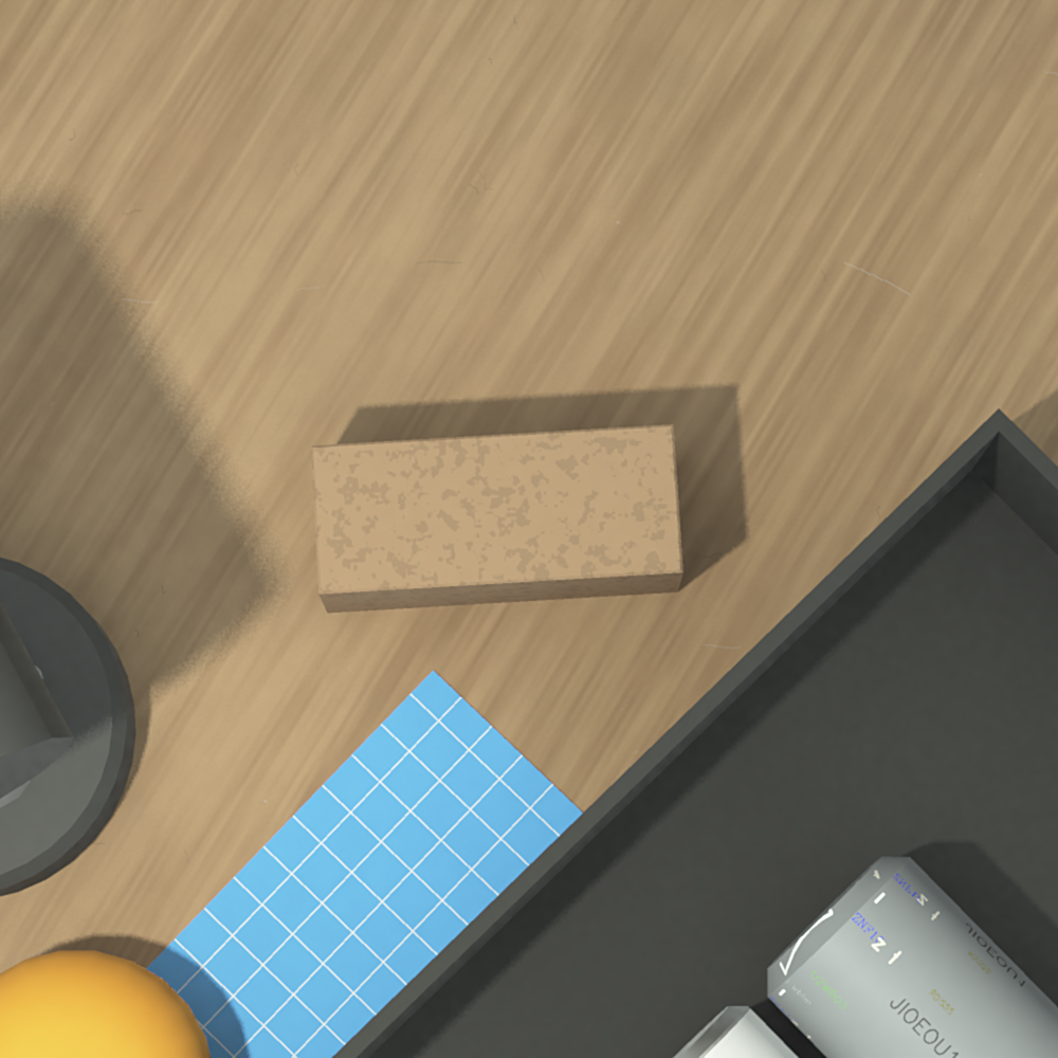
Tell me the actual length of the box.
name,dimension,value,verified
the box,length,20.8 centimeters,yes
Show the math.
Real size = 20.8 cm, as given
No estimate is needed, so the answer is 20.8 cm.
